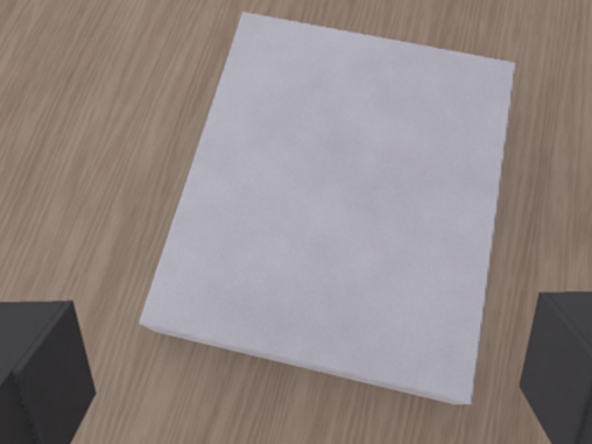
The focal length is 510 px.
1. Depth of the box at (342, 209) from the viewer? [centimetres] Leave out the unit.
20.6
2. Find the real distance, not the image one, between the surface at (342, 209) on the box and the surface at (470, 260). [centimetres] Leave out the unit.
5.4
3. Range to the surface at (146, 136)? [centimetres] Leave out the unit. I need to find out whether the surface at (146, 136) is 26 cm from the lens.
24.6
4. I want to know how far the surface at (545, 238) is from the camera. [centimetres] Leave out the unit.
22.5
